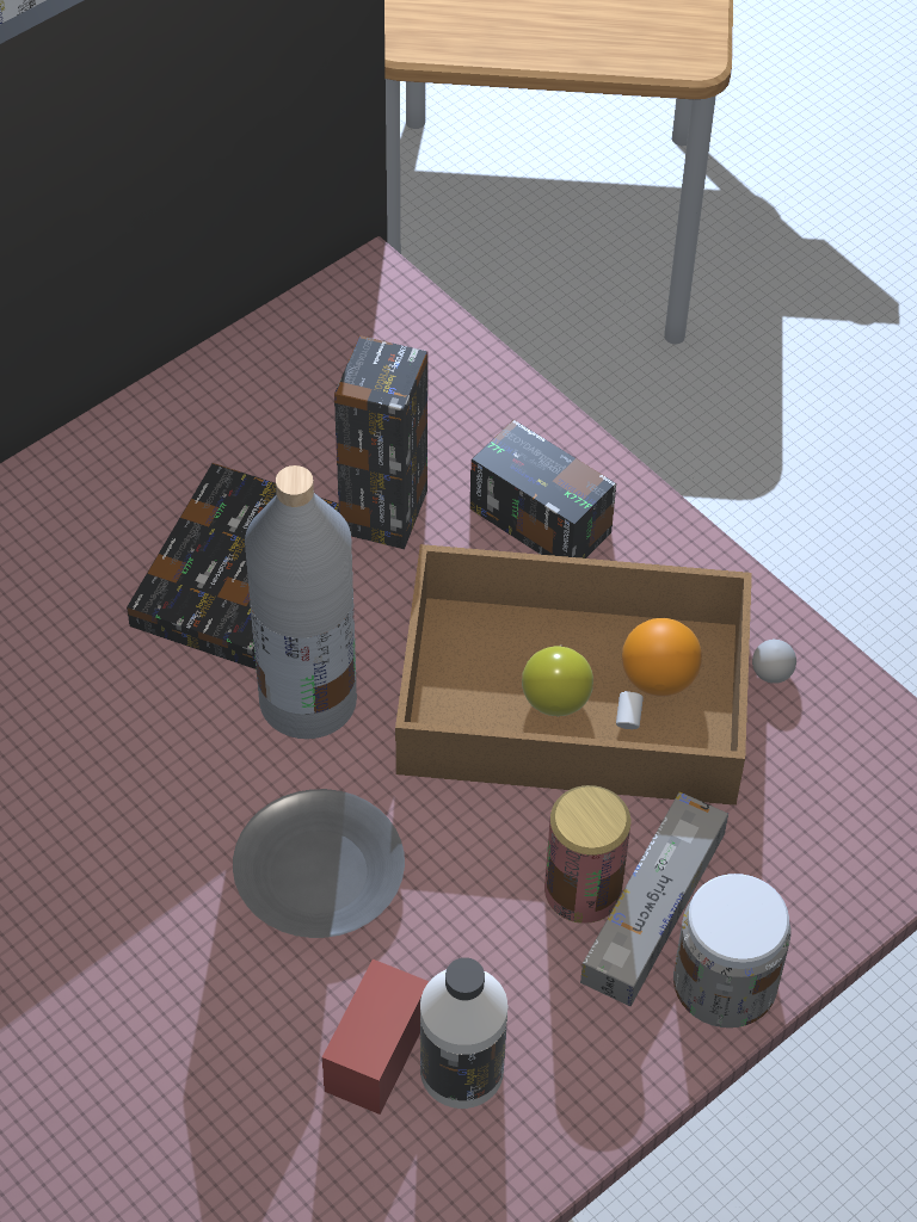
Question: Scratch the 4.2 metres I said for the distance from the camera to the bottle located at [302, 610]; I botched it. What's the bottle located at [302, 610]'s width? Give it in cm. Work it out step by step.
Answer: Distance from the camera ≈ 209.4 cm
Opposite edges: (251, 606), (352, 597)
Size in the image = √((352 − 251)² + (606 − 597)²) = 101 px
Focal length ≈ 2500 px
Physical size = distance from the camera × size in the image ÷ focal length = 209.4 × 101 ÷ 2500 = 8.5 cm
